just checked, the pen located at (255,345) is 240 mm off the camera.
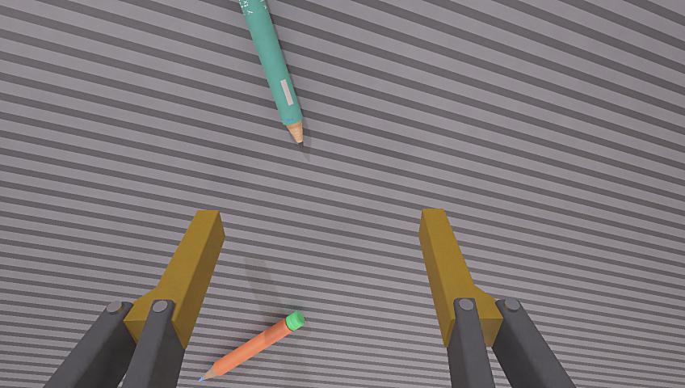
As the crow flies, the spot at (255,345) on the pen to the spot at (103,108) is 157 mm.
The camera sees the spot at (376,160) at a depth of 193 mm.
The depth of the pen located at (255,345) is 240 mm.
